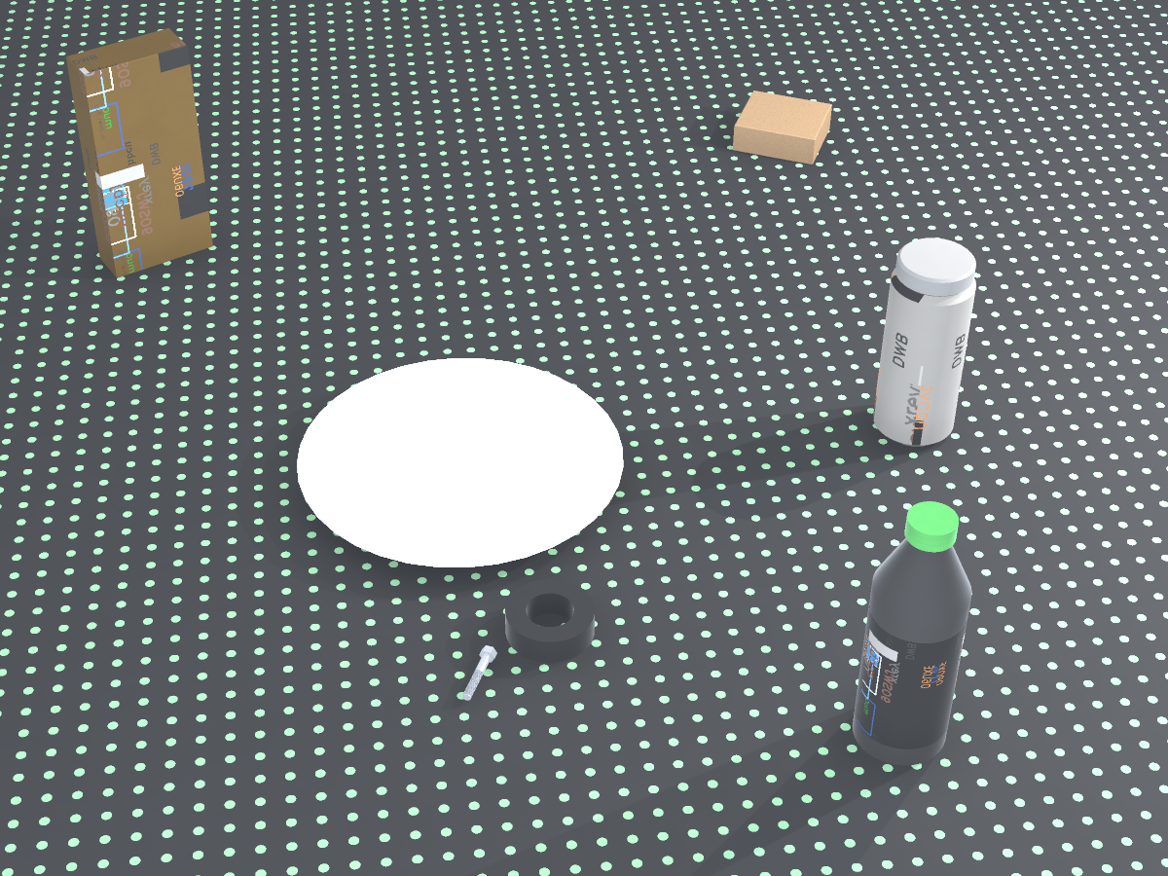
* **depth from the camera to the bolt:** 1.32 m.
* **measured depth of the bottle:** 1.21 m.
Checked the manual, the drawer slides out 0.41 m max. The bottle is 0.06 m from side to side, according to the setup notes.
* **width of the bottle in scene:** 0.06 m.
